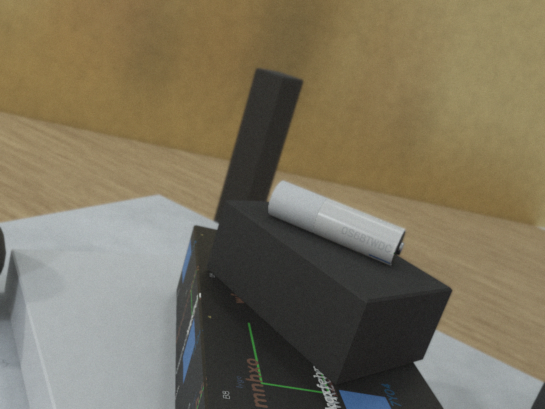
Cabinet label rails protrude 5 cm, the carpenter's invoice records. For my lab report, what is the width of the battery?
The battery: about 1.4 cm.
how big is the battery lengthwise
That's around 5.1 cm.
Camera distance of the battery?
Approximately 20.1 cm.
